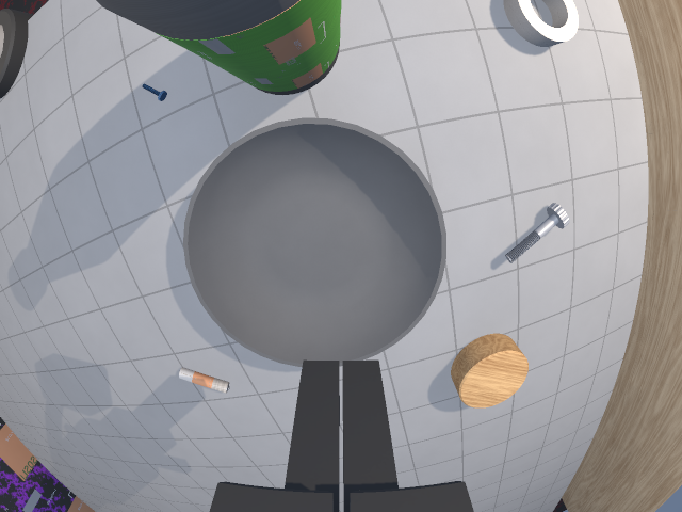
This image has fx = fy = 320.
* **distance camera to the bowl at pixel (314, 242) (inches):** 7.9
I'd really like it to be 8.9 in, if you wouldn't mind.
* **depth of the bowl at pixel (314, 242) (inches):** 7.9
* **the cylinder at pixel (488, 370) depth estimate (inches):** 8.4
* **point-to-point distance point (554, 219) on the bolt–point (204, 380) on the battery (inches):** 11.7
